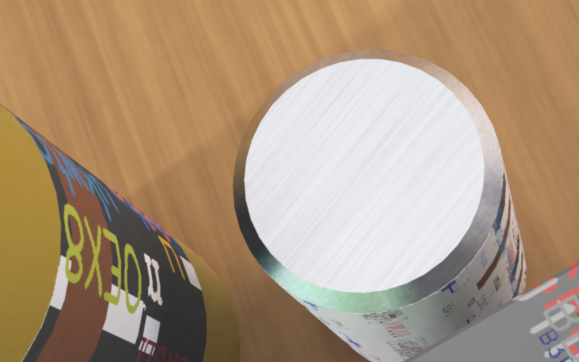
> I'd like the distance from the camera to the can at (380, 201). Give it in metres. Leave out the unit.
0.312
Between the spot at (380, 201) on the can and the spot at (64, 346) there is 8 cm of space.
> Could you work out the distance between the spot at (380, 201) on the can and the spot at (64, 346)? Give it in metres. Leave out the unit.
0.08
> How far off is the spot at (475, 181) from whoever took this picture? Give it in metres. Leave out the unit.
0.307
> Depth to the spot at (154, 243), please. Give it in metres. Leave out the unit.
0.367
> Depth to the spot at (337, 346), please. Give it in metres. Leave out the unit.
0.428
